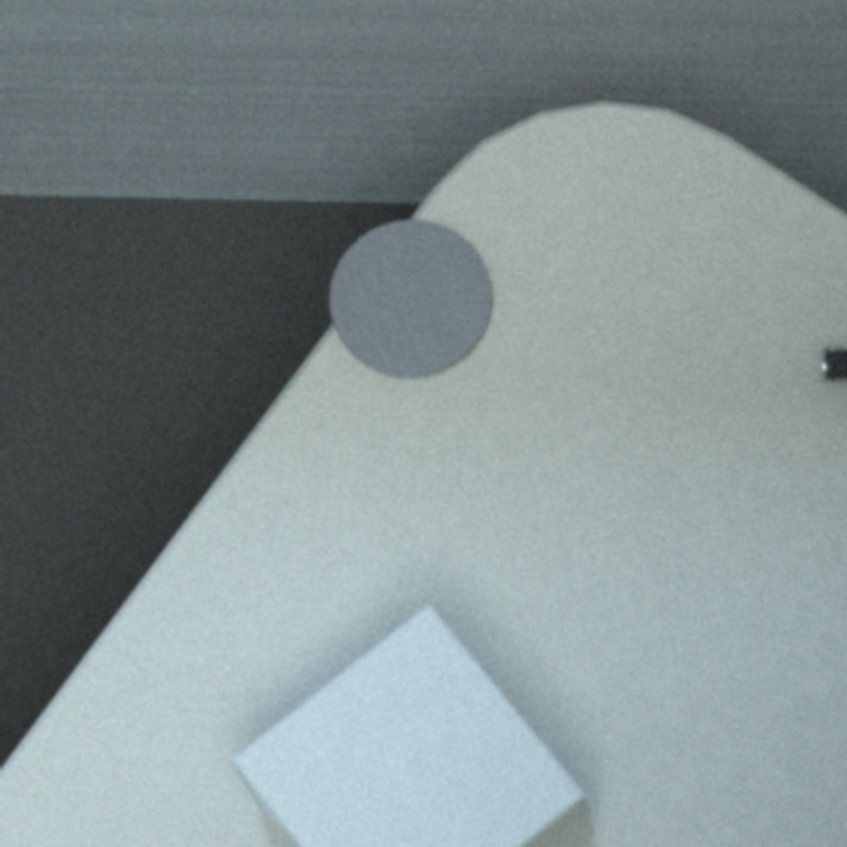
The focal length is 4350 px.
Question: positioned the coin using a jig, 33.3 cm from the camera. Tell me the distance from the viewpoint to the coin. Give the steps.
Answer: Depth ~ 33.3 cm (as stated)
There's nothing to calculate: the depth is 33.3 cm.
